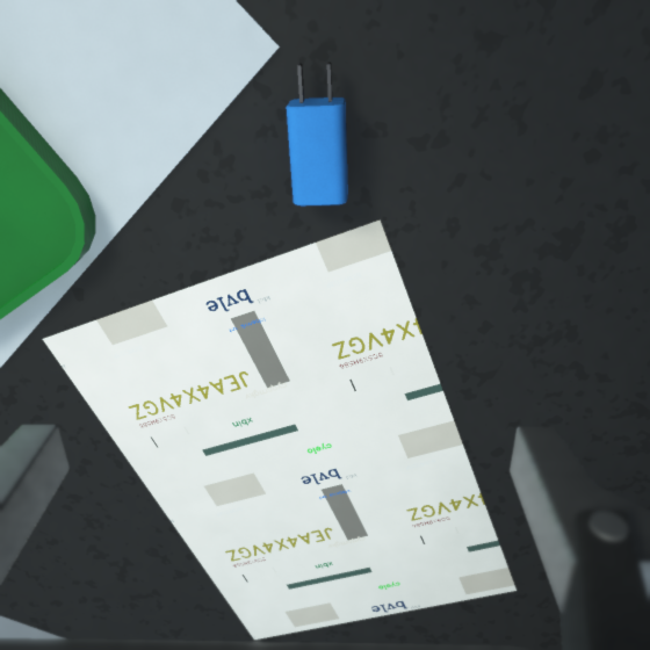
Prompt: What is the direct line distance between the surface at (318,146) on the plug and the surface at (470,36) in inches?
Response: 3.2 inches.

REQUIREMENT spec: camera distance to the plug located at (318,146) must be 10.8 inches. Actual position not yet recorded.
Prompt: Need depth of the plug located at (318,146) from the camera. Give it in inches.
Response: 10.5 inches.

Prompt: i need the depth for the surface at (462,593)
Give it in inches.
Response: 17.3 inches.

